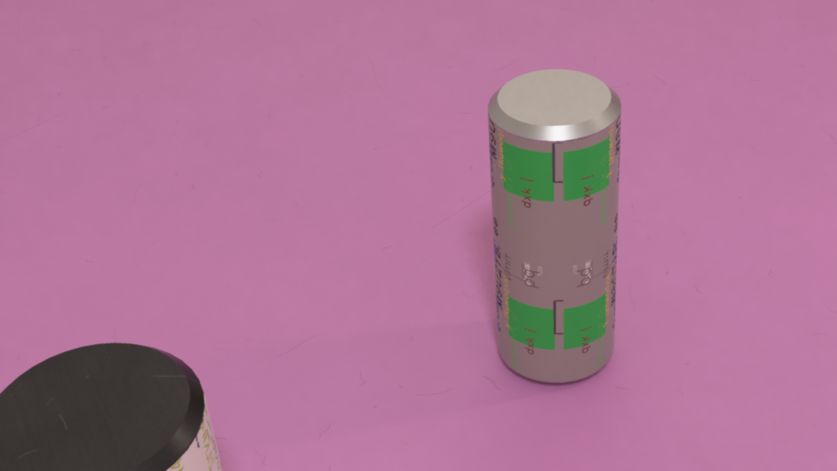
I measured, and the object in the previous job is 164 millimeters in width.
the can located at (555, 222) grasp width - 52 millimeters
